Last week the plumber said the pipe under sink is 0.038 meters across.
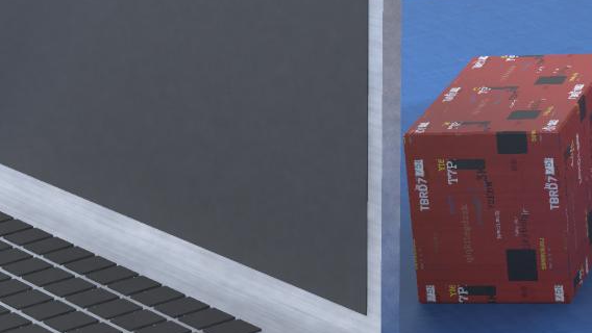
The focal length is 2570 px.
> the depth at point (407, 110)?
The depth is 1.281 meters.
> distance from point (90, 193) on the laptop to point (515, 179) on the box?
It comes to 0.22 meters.
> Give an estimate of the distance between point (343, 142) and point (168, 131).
roughly 0.132 meters
